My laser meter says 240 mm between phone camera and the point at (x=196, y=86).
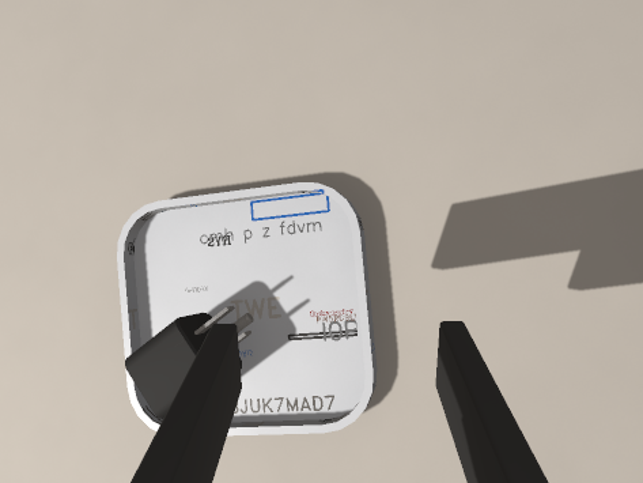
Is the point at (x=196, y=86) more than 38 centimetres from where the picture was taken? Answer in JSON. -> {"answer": false}
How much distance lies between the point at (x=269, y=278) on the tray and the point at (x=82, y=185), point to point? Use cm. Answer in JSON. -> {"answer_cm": 11}
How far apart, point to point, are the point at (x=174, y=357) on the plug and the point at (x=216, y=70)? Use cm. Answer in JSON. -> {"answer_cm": 13.2}
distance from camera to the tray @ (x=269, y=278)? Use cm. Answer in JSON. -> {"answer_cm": 22.4}
